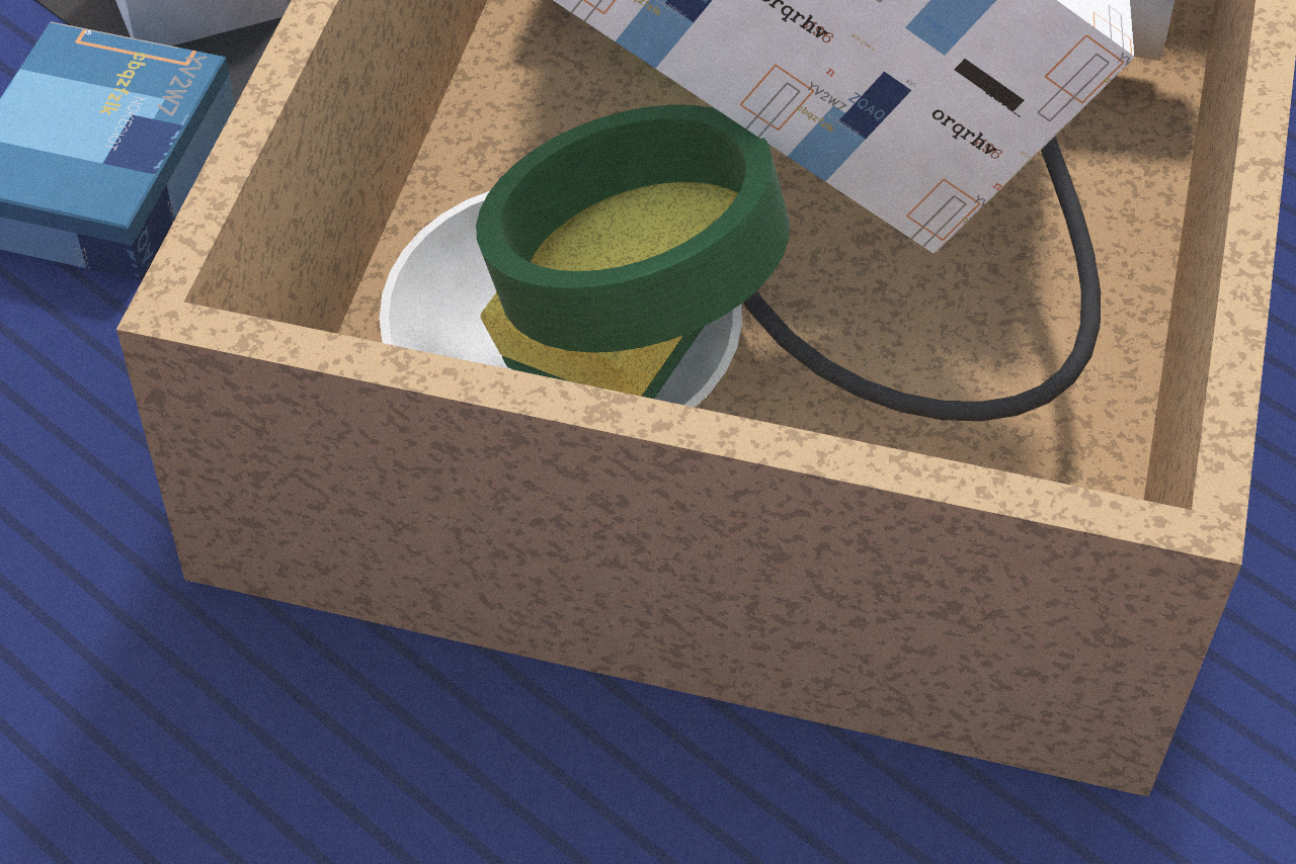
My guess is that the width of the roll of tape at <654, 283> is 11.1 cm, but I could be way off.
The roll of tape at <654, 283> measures 8.8 cm across.
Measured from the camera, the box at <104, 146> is 76.3 cm away.
